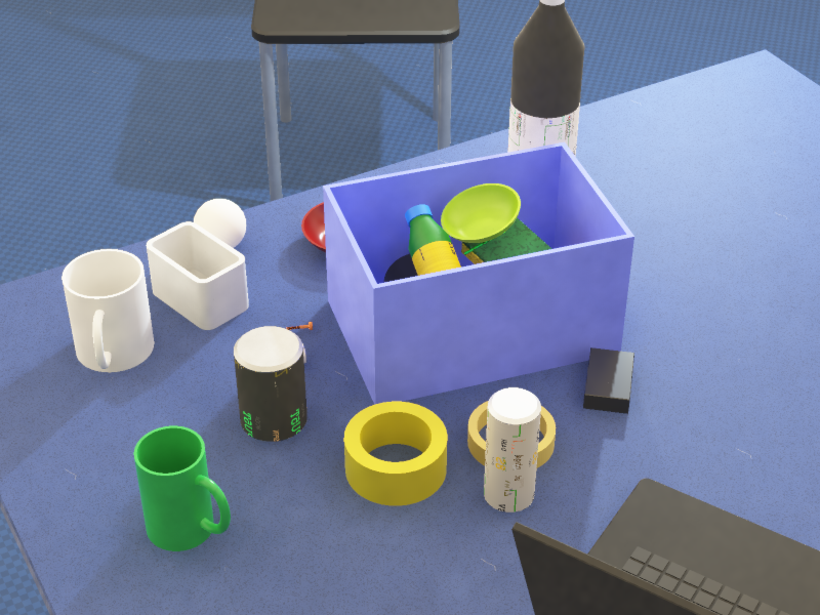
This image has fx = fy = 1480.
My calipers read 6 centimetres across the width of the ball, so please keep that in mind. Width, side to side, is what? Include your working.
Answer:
Real size = 6.0 cm, as given
Answer: 6.0 cm
